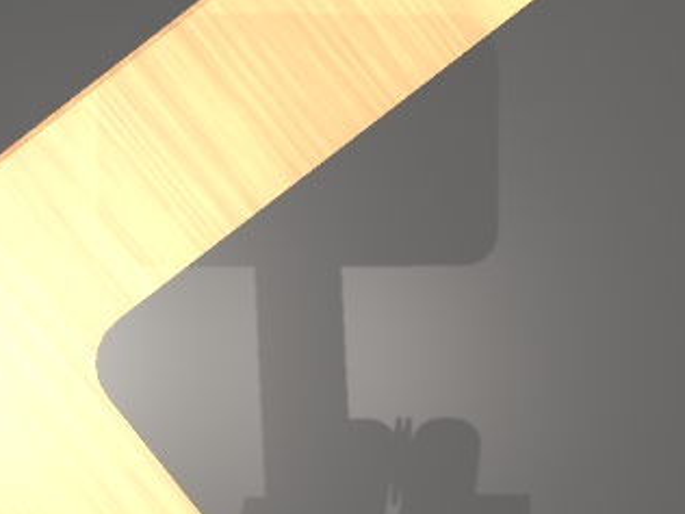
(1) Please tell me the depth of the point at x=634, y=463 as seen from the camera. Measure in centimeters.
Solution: 24.1
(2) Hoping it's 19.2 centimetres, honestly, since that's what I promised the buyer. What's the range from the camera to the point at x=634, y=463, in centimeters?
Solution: 24.1
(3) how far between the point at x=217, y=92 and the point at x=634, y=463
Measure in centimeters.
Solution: 12.3
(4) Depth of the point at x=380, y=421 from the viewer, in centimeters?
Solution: 24
